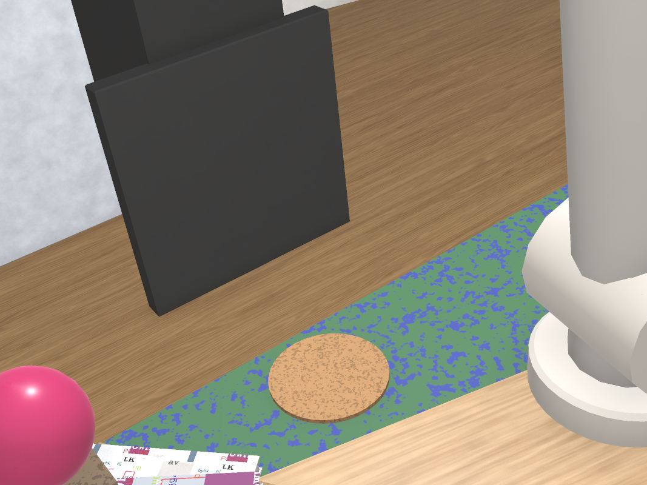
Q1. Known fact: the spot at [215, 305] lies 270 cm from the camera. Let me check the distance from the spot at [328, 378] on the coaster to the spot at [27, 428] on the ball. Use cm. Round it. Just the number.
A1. 40

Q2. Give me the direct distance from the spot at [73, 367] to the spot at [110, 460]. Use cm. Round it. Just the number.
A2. 190

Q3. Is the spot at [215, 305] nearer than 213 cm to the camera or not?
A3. no

